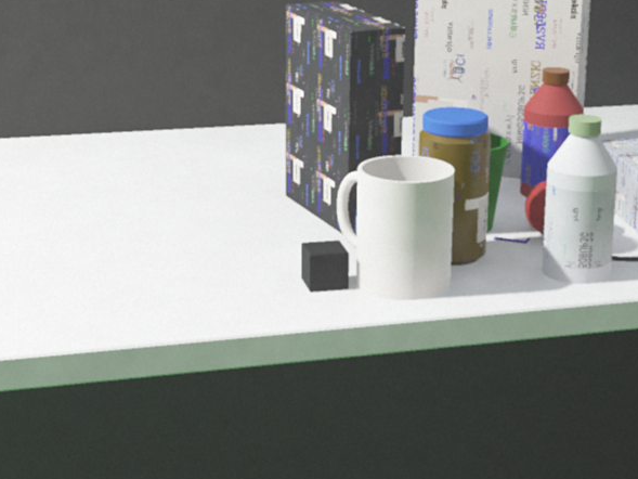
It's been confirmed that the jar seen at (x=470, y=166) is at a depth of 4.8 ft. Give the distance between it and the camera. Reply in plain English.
The depth at the jar seen at (x=470, y=166) is 4.8 ft.
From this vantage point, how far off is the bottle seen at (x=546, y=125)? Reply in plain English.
The bottle seen at (x=546, y=125) sits 5.5 ft from the camera.
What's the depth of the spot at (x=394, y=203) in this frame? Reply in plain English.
Along the camera's viewing axis, the spot at (x=394, y=203) is 4.5 ft out.
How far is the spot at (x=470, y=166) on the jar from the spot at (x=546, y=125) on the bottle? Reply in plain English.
Measured in 3D, the distance from the spot at (x=470, y=166) on the jar to the spot at (x=546, y=125) on the bottle is 0.8 ft.
